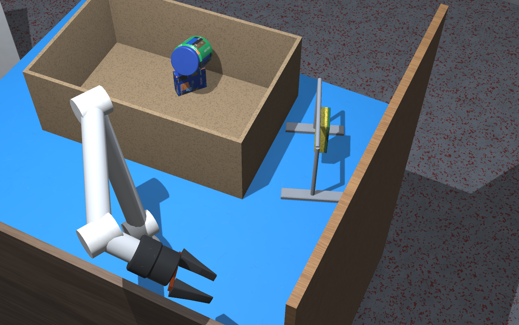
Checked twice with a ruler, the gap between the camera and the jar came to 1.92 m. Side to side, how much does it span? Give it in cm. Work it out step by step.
Distance = 192.0 cm (your figure)
Endpoints: (182, 42), (200, 68)
Span in pixels = √((200 - 182)² + (68 - 42)²) = 32 px
Focal length ≈ 720 px
Real span = distance · span in pixels / focal length = 192.0 · 32 / 720 = 8.5 cm
